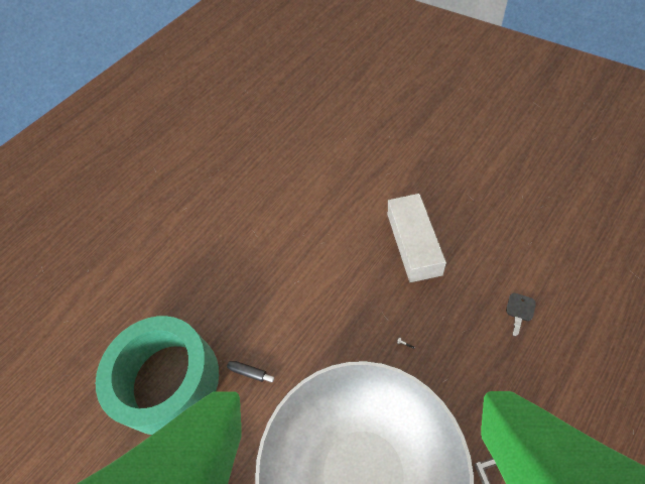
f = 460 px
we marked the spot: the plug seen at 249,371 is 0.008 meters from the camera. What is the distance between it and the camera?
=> It looks closer to 0.465 meters, so I'd double-check that 0.008 meters.
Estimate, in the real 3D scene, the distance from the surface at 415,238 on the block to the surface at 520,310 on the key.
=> 0.132 meters
